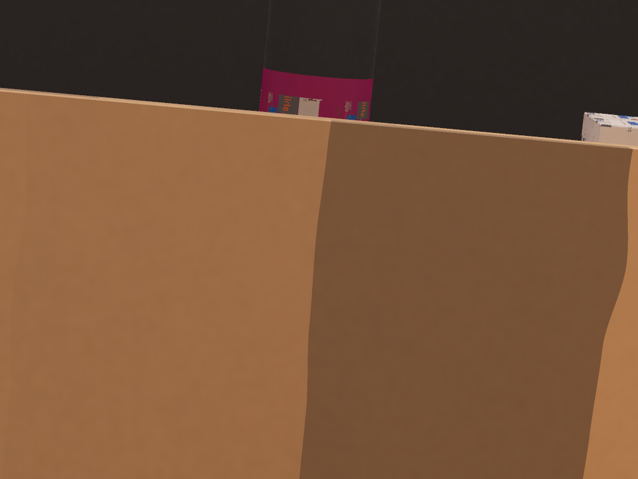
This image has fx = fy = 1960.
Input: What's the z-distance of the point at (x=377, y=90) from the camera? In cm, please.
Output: 205.3 cm
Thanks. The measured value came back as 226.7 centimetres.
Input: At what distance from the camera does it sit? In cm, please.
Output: 226.7 cm
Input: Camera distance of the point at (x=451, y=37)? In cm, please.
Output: 226.4 cm
